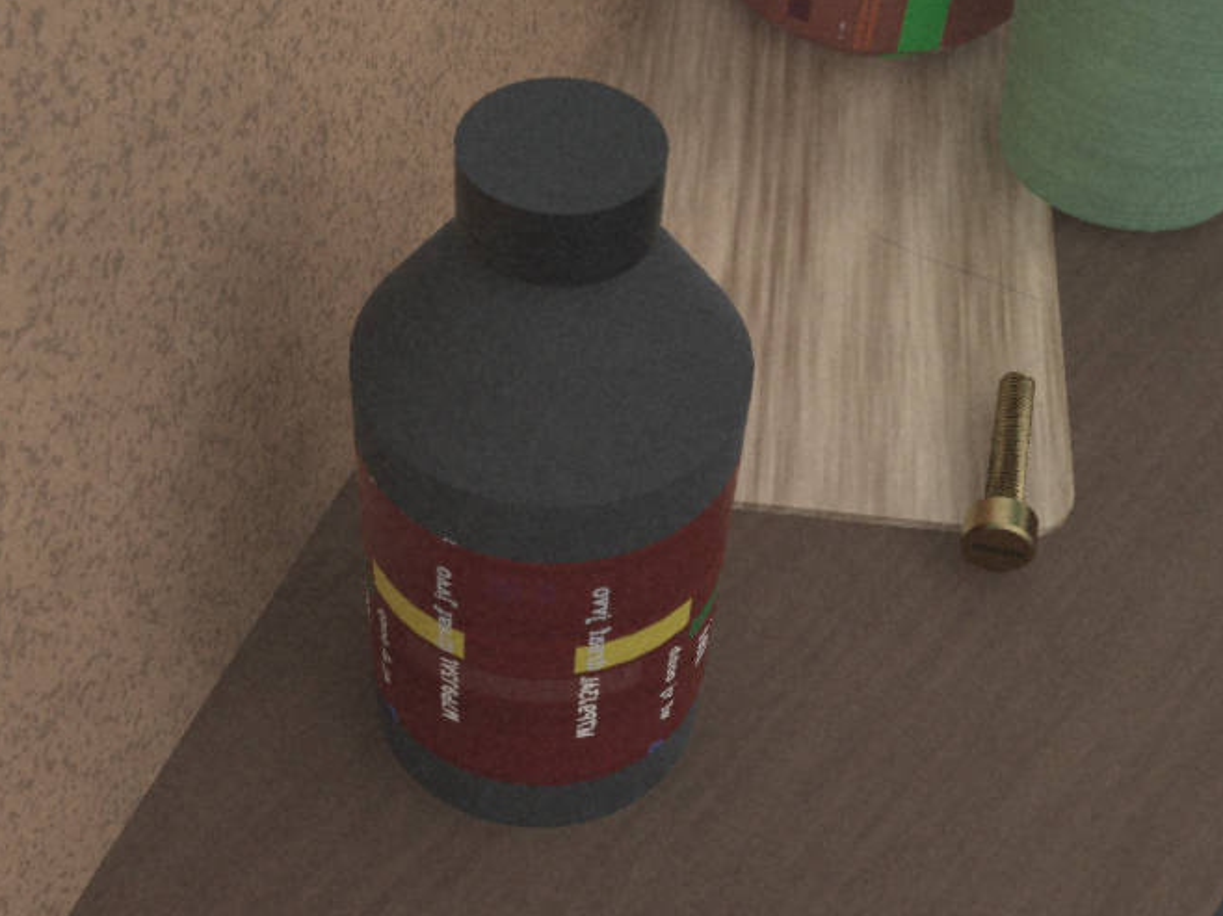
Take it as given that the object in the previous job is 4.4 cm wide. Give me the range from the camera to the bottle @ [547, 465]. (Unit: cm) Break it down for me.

Physical size ≈ 5.9 cm
Edges: (355, 453), (740, 453)
Apparent size = 740 − 355 = 385 px
Focal length ≈ 1790 px
Distance from the camera = focal length × physical size / apparent size = 1790 × 5.9 / 385 = 27.4 cm
